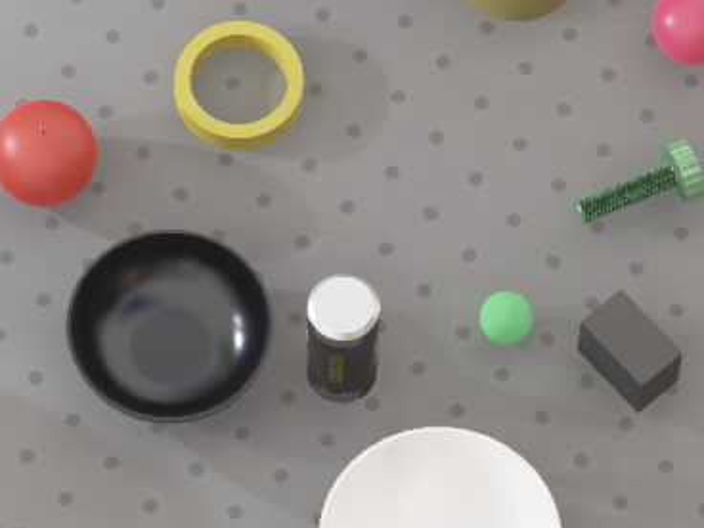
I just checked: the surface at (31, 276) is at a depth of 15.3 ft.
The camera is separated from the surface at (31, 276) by 15.3 ft.
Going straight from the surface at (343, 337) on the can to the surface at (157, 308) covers 0.6 ft.
